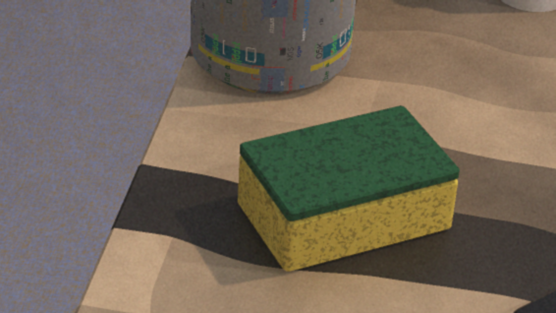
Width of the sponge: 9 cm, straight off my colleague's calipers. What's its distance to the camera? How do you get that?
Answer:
True size ≈ 9.0 cm (given)
Opposite edges: (332, 122), (365, 250)
Apparent size = √((365 − 332)² + (250 − 122)²) = 132 px
Focal length ≈ 1500 px
Distance = focal length × true size ÷ apparent size = 1500 × 9.0 ÷ 132 = 102.3 cm
